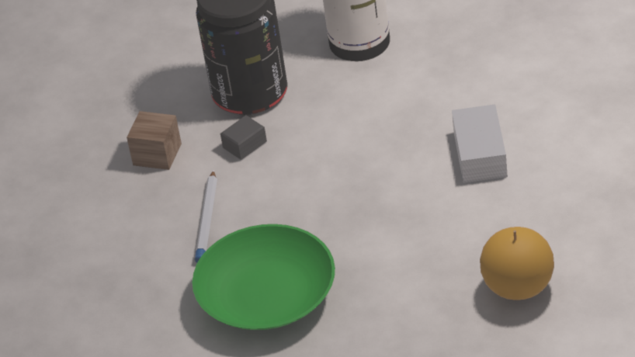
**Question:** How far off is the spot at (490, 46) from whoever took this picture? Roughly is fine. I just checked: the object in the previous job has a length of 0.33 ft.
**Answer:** 8 ft

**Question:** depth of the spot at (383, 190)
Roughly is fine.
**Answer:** 7 ft

